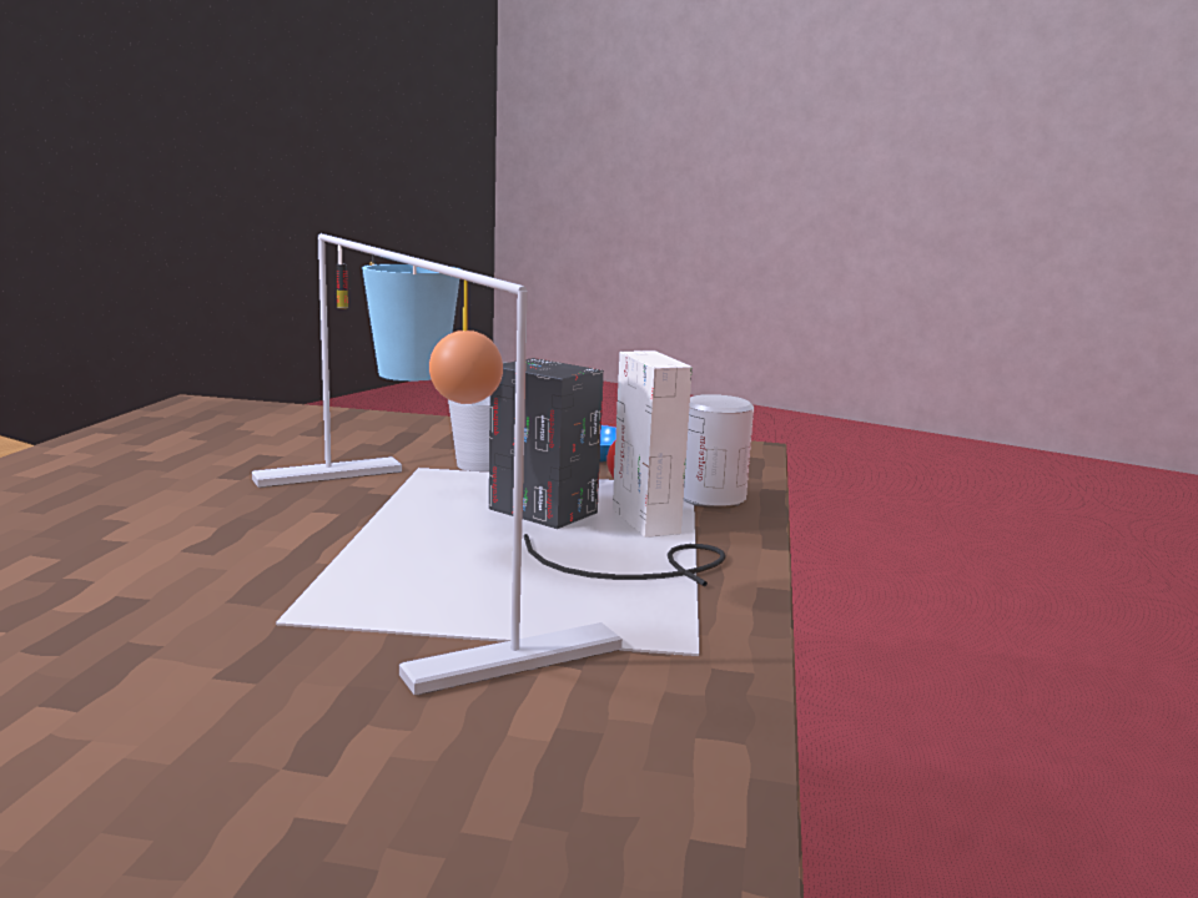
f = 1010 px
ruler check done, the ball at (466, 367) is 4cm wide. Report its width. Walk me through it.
Real size ≈ 4.0 cm (as stated)
Answer: 4.0 cm
